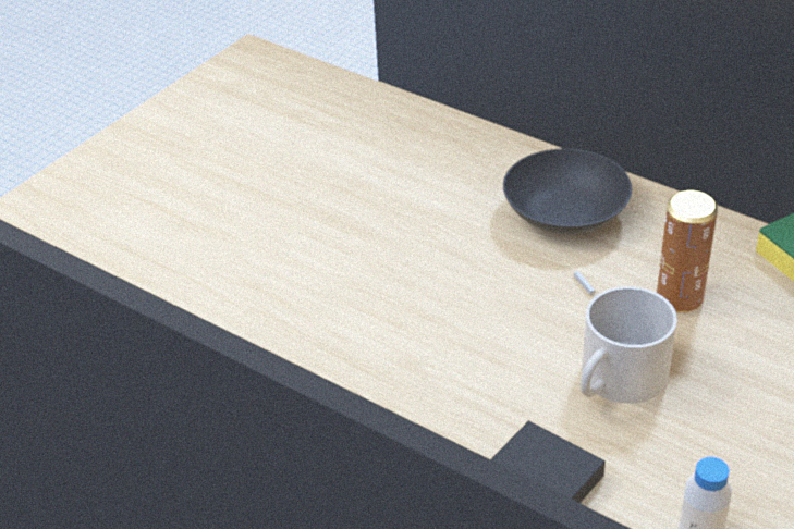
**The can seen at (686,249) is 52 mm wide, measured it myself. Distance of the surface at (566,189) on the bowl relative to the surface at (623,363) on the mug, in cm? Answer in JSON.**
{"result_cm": 36.6}

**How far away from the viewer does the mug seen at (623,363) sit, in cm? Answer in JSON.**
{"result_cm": 132.5}

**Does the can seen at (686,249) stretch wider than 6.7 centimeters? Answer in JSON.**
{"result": false}

